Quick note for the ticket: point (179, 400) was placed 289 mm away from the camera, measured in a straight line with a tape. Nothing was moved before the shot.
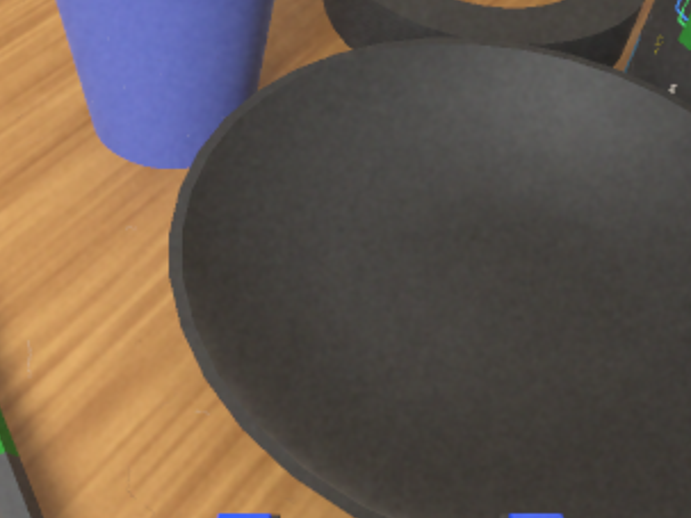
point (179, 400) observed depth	289 mm
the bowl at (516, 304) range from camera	324 mm
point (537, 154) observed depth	356 mm
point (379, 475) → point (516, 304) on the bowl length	92 mm
